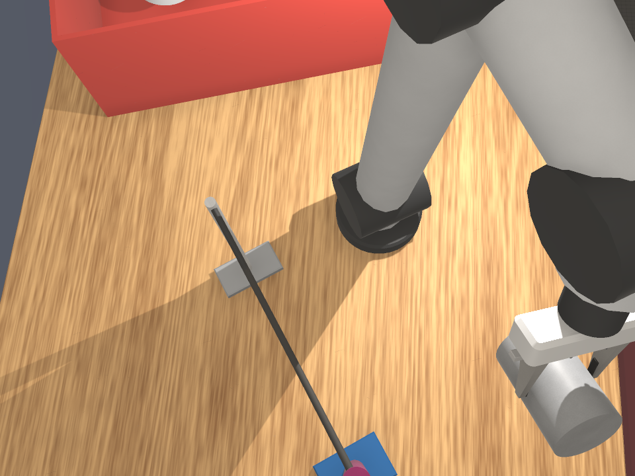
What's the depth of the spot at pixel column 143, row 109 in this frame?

Close to 112.1 cm.

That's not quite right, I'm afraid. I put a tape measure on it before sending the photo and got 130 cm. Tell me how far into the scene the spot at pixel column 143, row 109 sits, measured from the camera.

According to the information above, 130 cm.

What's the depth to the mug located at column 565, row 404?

The camera is 63.9 cm from the mug located at column 565, row 404.

